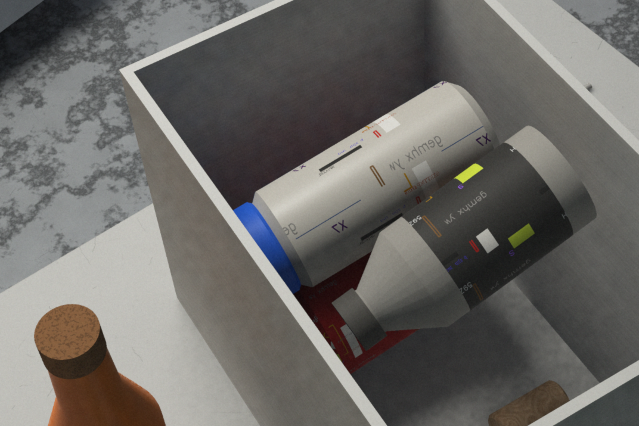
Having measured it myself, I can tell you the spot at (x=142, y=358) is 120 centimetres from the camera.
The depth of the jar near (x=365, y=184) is 99.1 centimetres.
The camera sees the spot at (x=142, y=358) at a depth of 120 centimetres.
